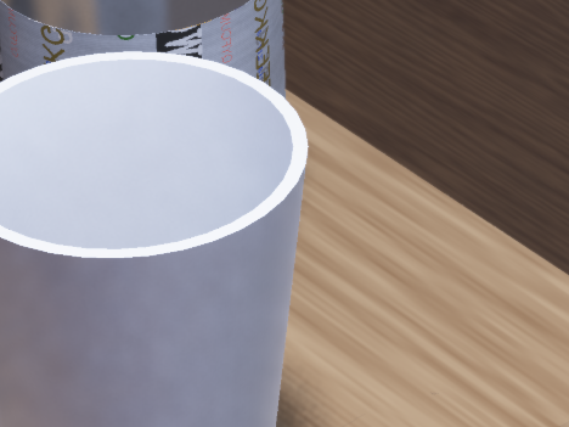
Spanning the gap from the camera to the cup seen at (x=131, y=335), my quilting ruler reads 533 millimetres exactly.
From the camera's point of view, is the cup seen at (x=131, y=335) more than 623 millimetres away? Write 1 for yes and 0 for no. 0
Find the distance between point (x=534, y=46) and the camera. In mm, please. 1837 millimetres
